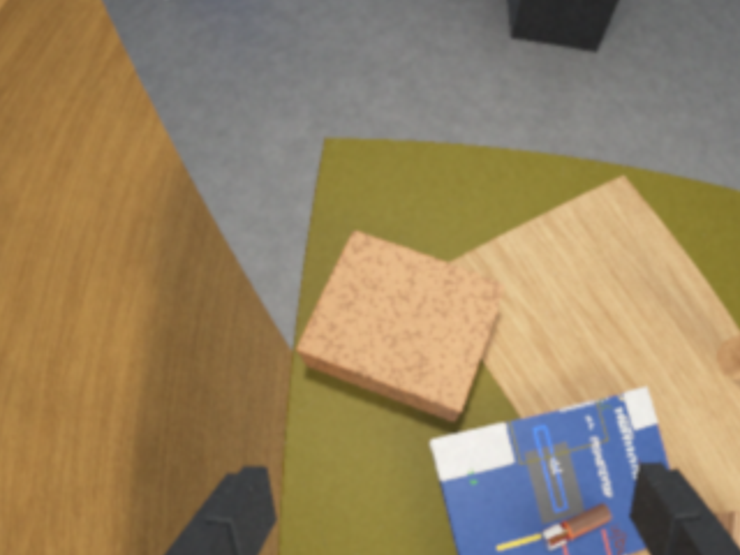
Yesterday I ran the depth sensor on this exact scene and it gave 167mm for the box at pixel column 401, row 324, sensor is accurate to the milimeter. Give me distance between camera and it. 167mm.
